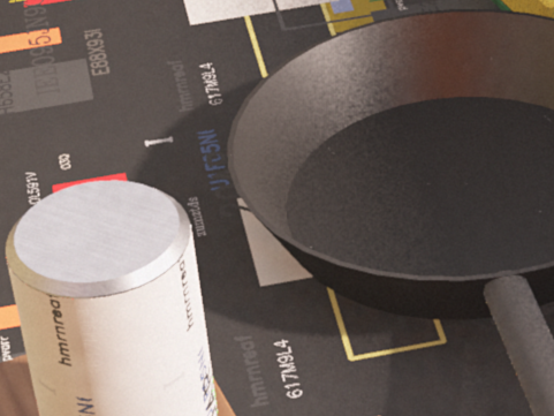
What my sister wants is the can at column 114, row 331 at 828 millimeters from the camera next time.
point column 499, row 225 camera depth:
1164 millimeters.
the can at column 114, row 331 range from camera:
889 millimeters.
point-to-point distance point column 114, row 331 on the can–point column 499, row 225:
330 millimeters.
